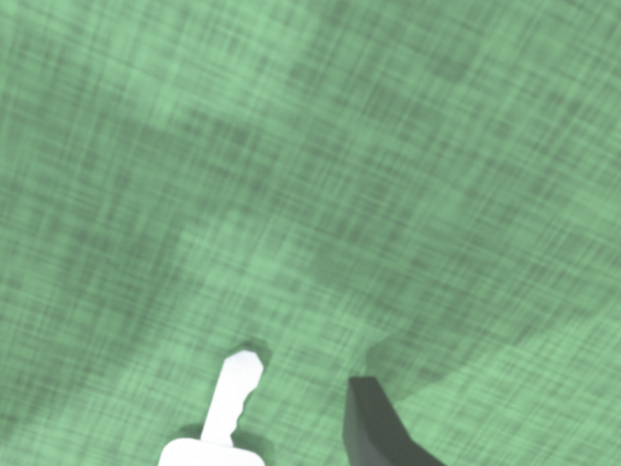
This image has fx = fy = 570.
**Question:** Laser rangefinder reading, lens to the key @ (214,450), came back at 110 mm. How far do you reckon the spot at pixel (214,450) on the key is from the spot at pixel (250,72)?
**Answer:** Approximately 72 mm.

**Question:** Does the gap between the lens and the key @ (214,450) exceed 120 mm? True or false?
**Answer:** False.

